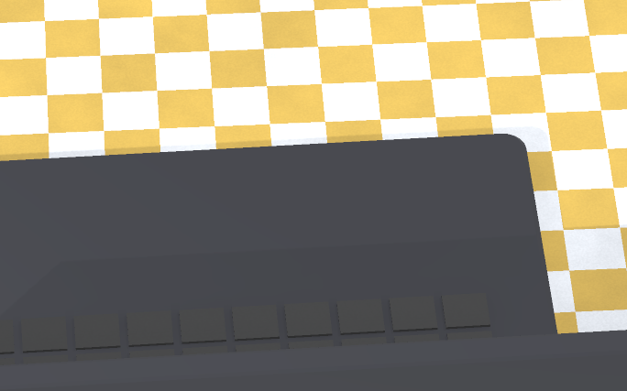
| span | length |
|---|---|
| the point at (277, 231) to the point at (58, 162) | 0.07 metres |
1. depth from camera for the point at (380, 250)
1.29 metres
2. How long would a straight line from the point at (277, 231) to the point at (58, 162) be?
0.07 metres
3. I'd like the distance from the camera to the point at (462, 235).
1.29 metres
